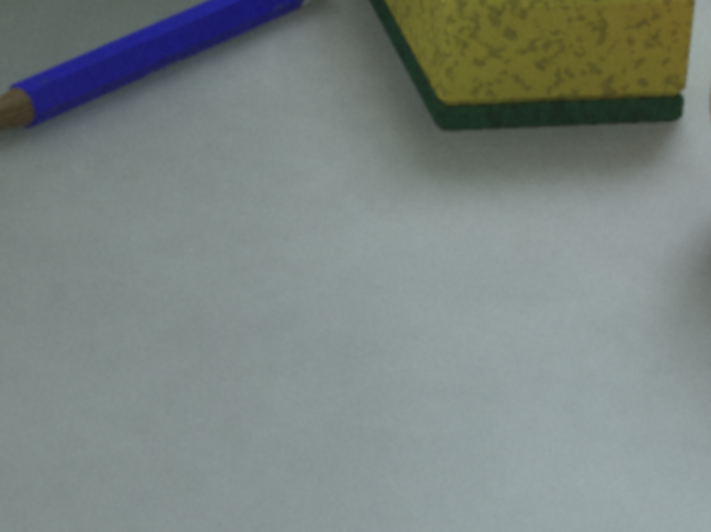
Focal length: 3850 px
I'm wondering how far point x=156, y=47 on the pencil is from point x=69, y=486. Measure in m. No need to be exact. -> 0.18 m
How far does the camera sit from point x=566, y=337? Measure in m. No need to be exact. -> 0.78 m
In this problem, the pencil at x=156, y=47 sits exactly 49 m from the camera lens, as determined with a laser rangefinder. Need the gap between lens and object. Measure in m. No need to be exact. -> That 49 m doesn't fit this picture. I'd estimate 0.88 m.
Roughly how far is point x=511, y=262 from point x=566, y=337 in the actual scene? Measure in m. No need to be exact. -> 0.03 m
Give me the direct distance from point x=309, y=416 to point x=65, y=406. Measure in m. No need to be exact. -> 0.05 m
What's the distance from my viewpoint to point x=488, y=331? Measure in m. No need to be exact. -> 0.78 m
